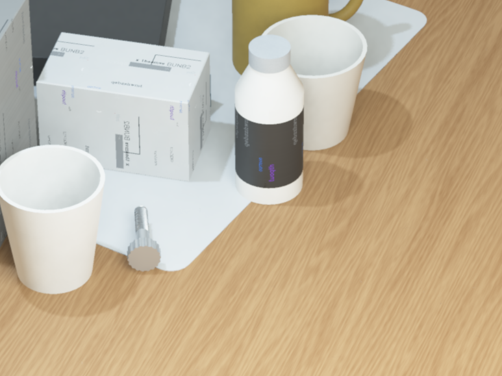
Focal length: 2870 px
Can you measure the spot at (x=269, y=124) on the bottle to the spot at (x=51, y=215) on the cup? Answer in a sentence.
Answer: Measured in 3D, the distance from the spot at (x=269, y=124) on the bottle to the spot at (x=51, y=215) on the cup is 0.19 m.
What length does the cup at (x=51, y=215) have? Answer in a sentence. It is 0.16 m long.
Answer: The longest visible dimension of the cup at (x=51, y=215) is 0.16 m.
